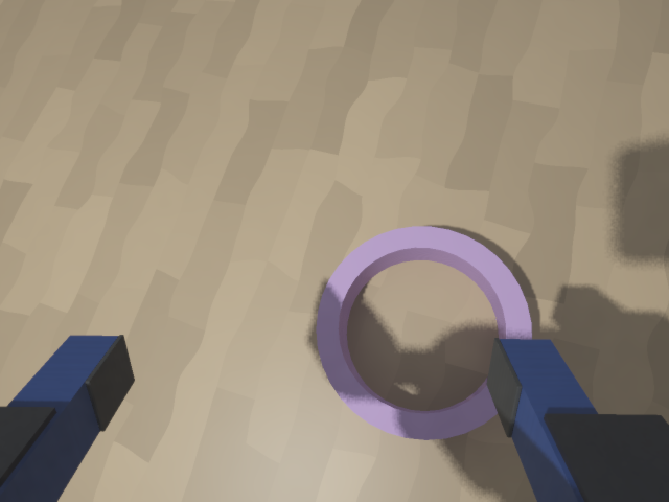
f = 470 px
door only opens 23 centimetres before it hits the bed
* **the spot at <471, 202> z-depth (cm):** 25.2
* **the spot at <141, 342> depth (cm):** 26.7
